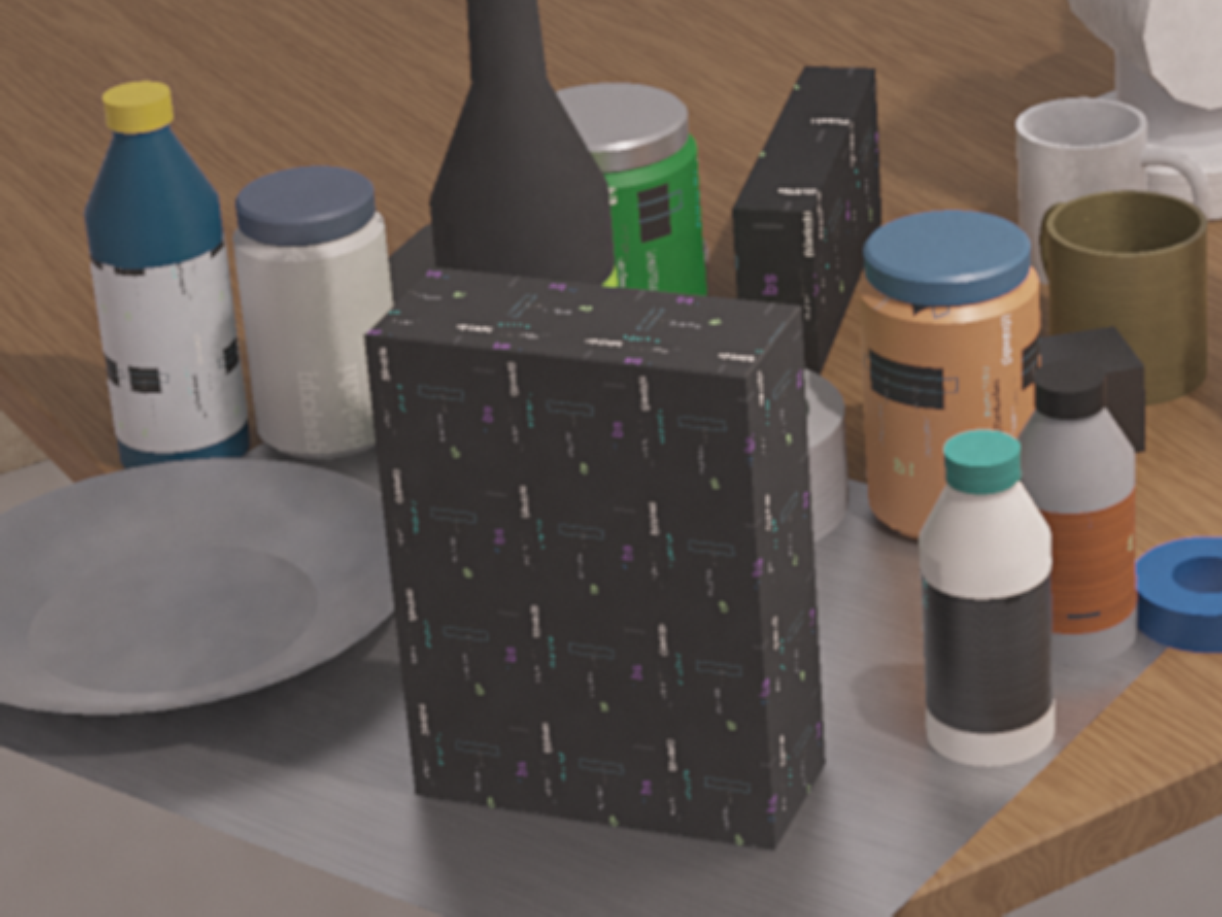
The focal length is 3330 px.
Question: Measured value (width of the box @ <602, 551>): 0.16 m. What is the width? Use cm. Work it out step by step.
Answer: Physical size = 16.0 cm, as given
No estimate is needed, so the answer is 16.0 cm.
